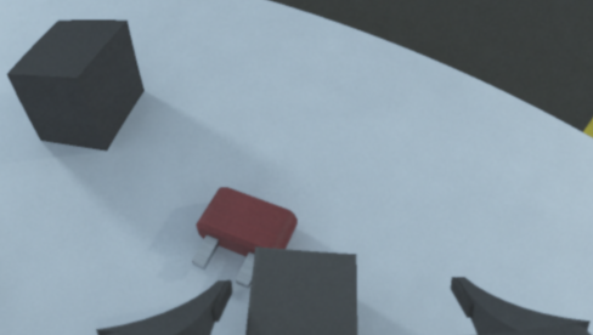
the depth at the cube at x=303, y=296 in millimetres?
136 millimeters
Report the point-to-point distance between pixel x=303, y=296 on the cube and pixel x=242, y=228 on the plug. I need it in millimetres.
54 millimeters
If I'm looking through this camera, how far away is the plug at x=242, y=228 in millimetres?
180 millimeters
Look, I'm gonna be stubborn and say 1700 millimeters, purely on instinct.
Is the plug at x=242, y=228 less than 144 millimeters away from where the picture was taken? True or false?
false
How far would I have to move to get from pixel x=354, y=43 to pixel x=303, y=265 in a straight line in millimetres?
213 millimeters
